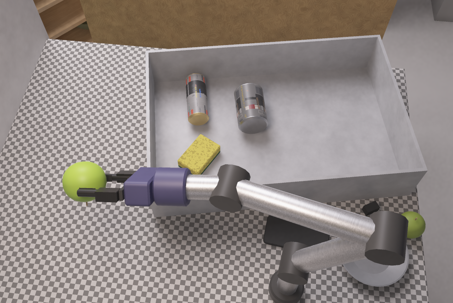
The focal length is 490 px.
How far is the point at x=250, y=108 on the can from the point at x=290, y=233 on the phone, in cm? About 31.3cm, straight-line.
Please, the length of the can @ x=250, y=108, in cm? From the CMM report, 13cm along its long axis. 13cm end to end.
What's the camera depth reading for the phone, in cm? 112cm.
